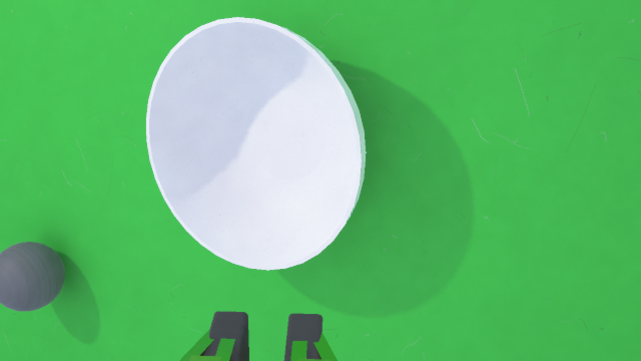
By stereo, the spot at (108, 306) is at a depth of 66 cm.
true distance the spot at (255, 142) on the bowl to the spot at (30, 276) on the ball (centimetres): 29.2
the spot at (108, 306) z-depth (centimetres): 66
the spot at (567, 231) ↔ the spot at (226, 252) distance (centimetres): 25.5
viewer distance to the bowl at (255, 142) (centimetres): 51.6
